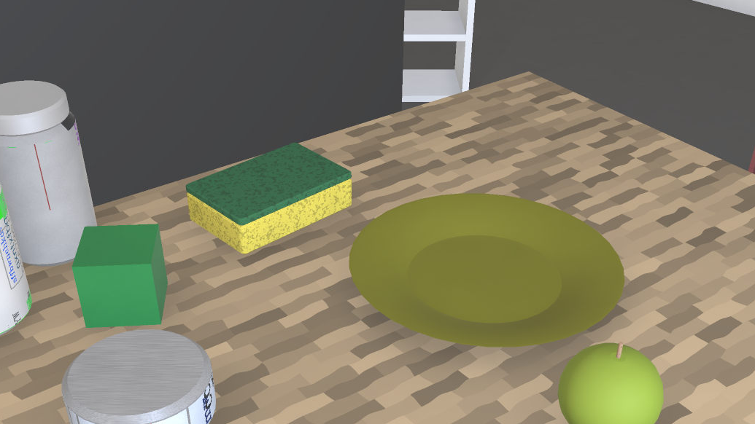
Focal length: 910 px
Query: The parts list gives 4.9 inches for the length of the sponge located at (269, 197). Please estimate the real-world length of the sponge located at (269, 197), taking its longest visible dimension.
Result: 4.9 inches
